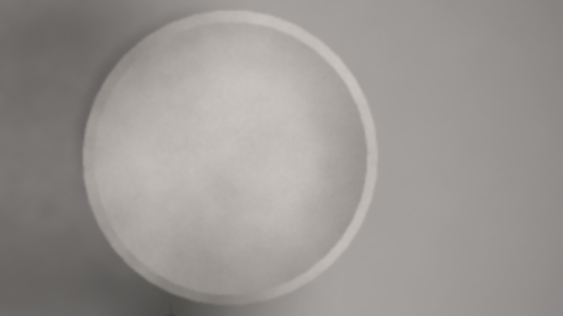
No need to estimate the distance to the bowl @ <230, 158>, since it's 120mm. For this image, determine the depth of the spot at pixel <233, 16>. 106mm from the camera.
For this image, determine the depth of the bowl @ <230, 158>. That's 120mm.
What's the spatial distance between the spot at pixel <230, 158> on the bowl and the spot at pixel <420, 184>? Straight line: 62mm.
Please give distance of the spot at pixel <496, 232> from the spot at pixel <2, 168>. I get 166mm.
